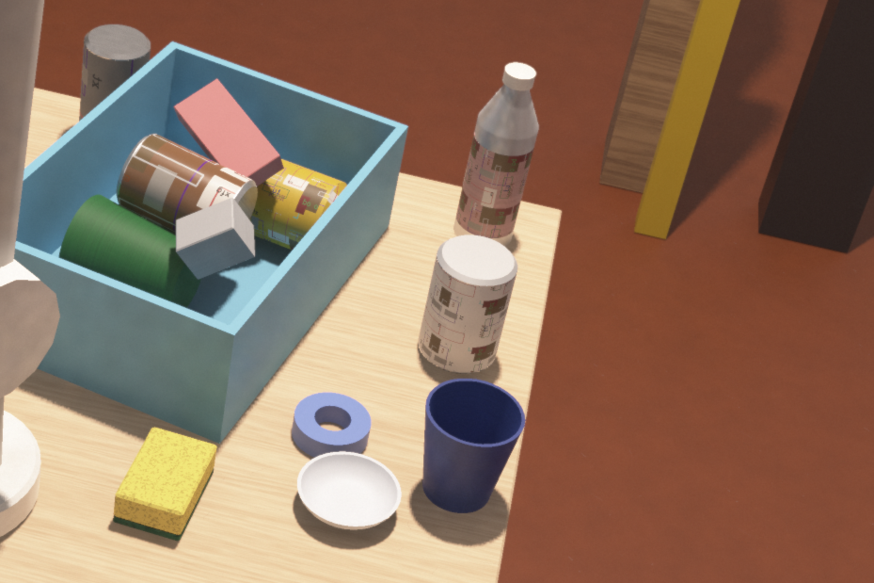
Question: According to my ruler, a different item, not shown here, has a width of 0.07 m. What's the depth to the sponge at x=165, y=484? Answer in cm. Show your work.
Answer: Real span ≈ 6.1 cm
Edge pixels: (131, 466), (198, 500)
Span in the image = √((198 - 131)² + (500 - 466)²) = 75 px
Focal length ≈ 1760 px
Depth = focal length · real span / span in the image = 1760 · 6.1 / 75 = 143.1 cm
